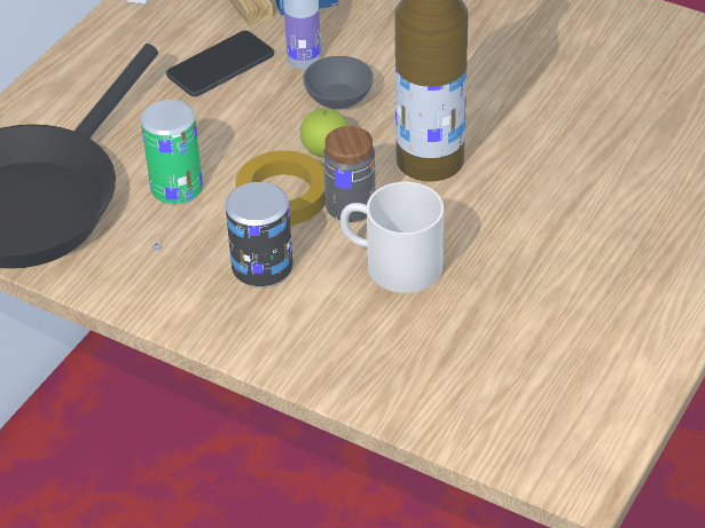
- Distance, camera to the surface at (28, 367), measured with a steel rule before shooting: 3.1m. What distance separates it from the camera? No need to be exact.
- Depth: 3.1m.
